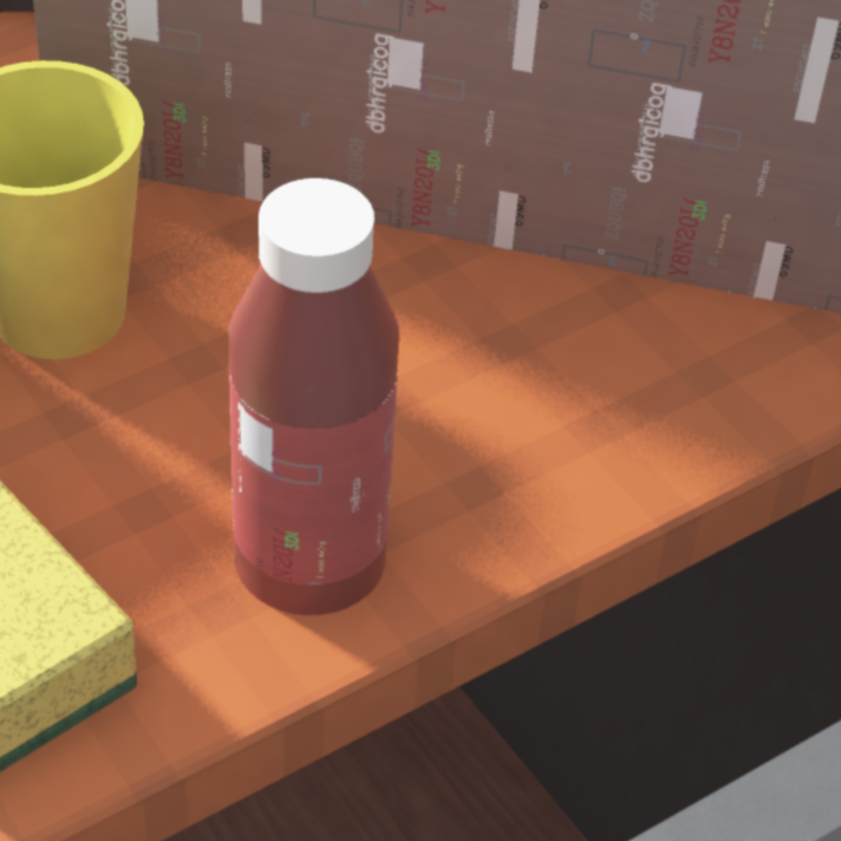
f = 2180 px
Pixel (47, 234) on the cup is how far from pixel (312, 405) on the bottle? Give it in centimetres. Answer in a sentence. My estimate is 13.3 centimetres.
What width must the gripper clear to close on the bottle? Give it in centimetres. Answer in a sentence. I'd say 4.6 centimetres.
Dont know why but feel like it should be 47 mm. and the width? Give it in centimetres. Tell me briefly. Maybe 4.6 centimetres.
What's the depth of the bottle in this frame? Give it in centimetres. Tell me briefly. Looks like 59.1 centimetres.
